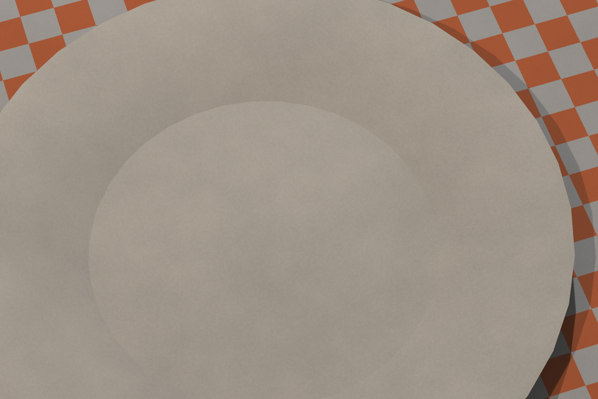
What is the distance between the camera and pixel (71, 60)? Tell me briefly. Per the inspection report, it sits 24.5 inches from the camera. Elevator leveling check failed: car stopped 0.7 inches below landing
The answer is 24.5 inches.
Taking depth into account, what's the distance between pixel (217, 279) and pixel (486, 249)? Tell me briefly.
I get 3.3 inches.
